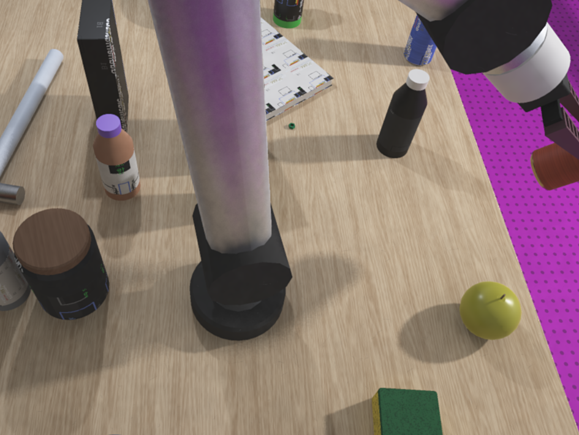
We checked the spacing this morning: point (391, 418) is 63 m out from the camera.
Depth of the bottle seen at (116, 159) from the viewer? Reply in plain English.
Its depth is about 73 cm.
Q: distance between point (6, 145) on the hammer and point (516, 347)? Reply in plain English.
Straight line: 76.7 cm.
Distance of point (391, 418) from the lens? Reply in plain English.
It looks closer to 63.2 cm, so I'd double-check that 63 m.
